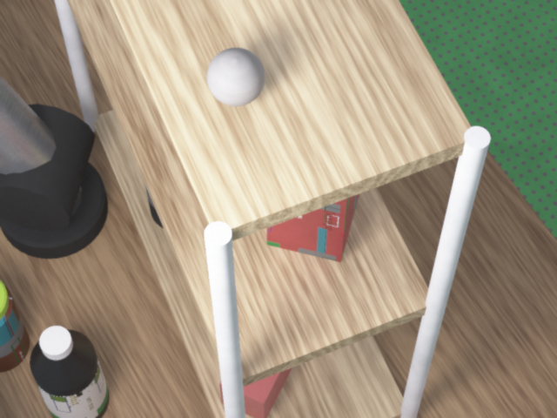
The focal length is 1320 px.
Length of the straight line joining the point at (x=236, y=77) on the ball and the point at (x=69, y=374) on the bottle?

About 50.6 cm apart.

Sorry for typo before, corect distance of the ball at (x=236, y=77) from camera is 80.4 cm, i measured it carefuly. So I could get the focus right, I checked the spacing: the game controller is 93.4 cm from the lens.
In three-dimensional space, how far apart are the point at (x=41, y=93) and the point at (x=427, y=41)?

Straight line: 96.4 cm.

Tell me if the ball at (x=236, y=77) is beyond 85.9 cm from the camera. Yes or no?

no

